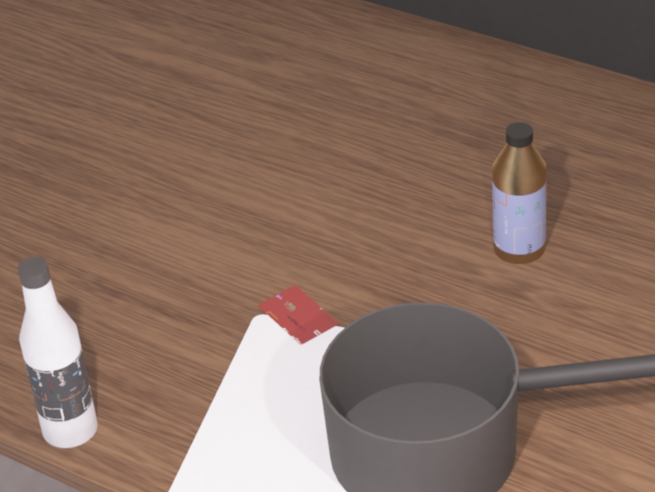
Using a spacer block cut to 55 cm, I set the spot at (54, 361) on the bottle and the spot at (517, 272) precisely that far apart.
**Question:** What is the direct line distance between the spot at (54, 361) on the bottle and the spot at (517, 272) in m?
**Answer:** 0.55 meters

